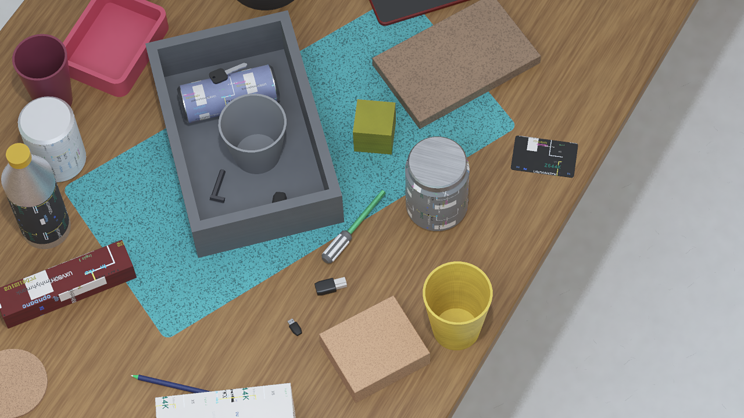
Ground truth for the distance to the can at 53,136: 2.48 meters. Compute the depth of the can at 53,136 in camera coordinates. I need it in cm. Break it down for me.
Depth ≈ 248.0 cm (from the question)
Answer: 248.0 cm
